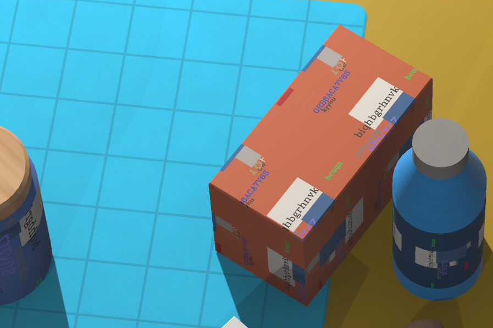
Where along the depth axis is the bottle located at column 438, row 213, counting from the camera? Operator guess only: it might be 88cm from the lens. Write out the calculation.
Physical size ≈ 5.0 cm
Opposite edges: (392, 207), (485, 211)
Size in the image = √((485 − 392)² + (211 − 207)²) = 93 px
Focal length ≈ 3110 px
Depth = focal length × physical size ÷ size in the image = 3110 × 5.0 ÷ 93 = 167.2 cm
